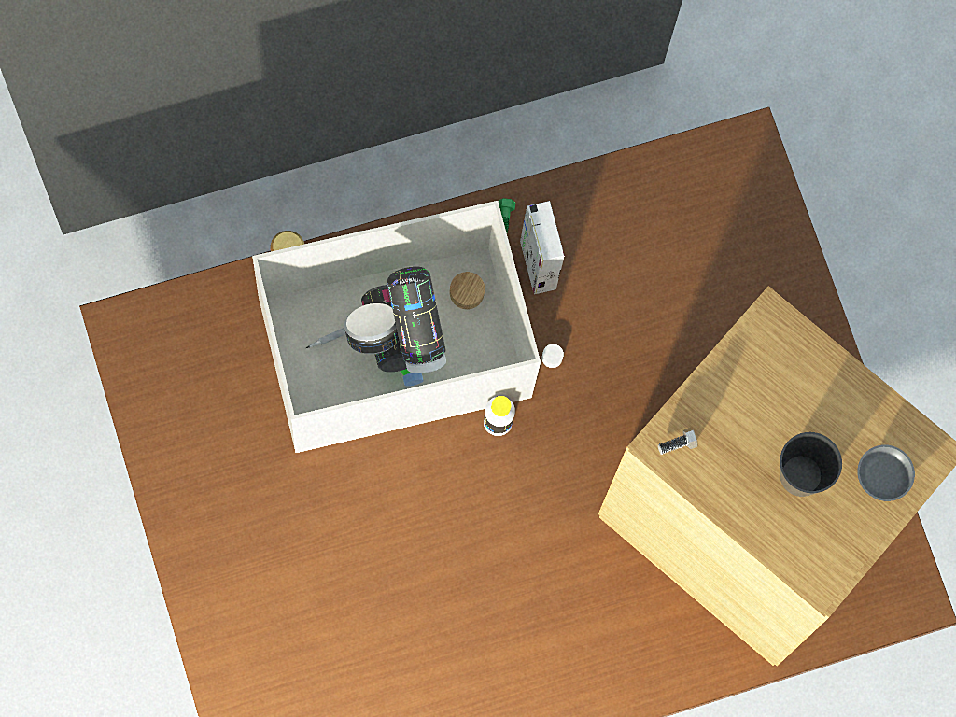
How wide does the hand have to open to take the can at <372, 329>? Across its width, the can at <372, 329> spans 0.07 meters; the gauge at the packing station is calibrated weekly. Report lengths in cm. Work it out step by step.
True size = 7.0 cm (from the question)
Answer: 7.0 cm
